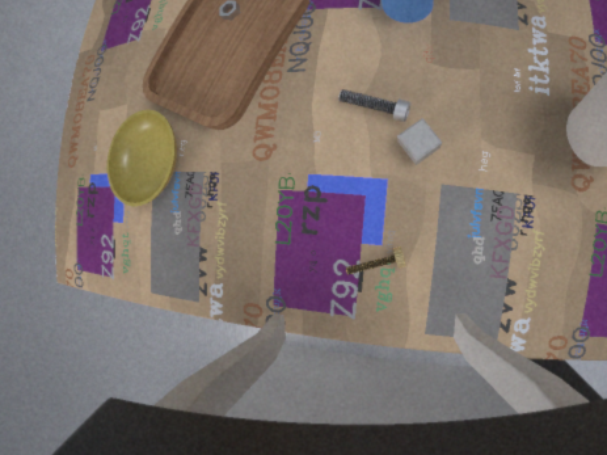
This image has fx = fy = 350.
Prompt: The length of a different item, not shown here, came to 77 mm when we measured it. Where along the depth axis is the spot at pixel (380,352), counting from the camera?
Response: 1007 mm

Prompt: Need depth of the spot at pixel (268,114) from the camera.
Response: 271 mm

